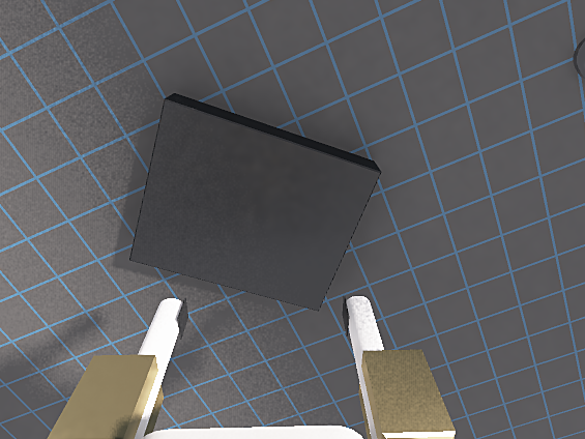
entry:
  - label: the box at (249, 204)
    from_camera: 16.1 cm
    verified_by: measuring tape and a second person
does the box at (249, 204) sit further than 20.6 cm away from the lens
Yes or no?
no

